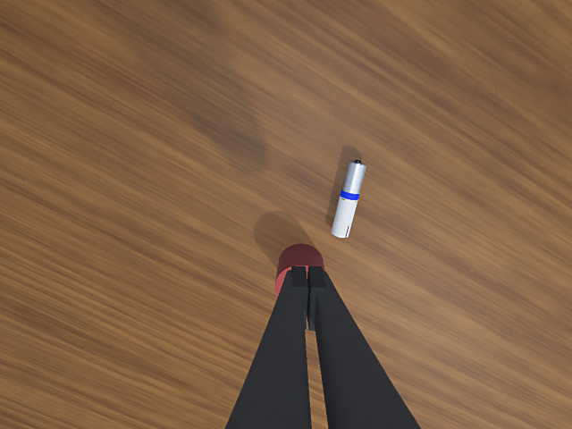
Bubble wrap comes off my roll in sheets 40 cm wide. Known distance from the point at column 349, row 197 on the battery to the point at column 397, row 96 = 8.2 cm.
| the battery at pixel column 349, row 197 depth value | 24.1 cm |
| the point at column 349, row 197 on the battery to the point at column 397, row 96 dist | 8.2 cm |
